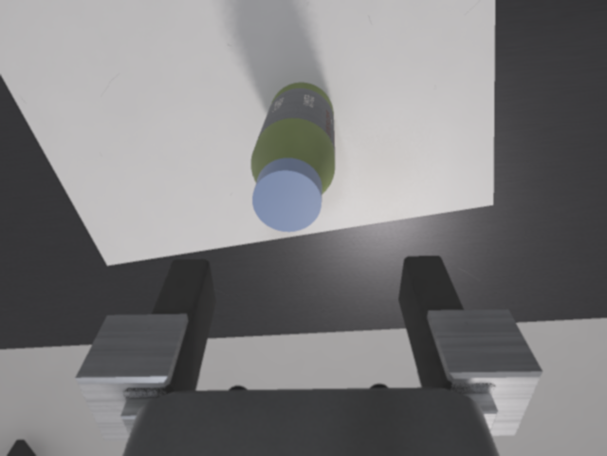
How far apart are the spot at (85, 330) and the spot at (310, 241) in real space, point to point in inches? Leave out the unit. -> 9.2
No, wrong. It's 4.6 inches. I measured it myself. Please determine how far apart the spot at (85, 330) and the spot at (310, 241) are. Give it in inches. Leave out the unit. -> 4.6
